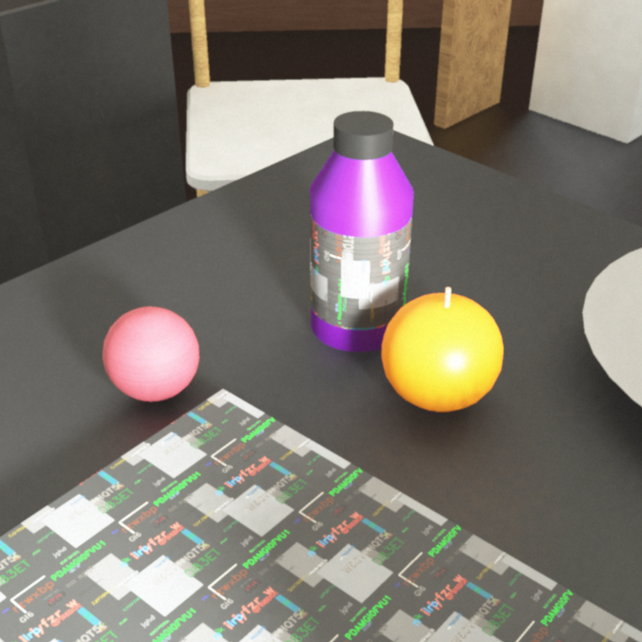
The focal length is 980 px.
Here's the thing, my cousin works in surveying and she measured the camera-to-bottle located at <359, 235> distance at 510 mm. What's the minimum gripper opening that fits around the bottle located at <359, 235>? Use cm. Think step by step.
Depth ≈ 51.0 cm (as stated)
Endpoints: (310, 231), (410, 231)
Size in the image = 410 - 310 = 100 px
Physical size = depth · size in the image / focal length = 51.0 · 100 / 980 = 5.2 cm
